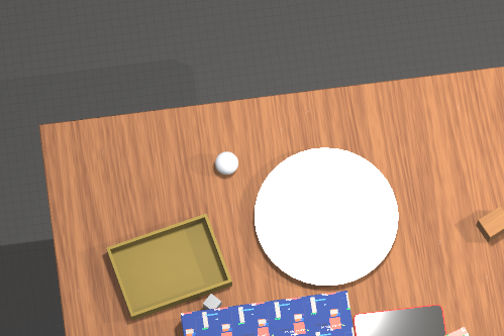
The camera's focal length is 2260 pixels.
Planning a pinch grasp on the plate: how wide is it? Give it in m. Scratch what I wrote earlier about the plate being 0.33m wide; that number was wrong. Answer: It measures about 0.25m.
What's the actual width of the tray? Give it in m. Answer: My estimate is 0.18m.
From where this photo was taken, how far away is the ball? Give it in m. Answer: About 3.88m.
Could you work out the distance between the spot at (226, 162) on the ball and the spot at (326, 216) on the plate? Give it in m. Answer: Just about 0.2m.
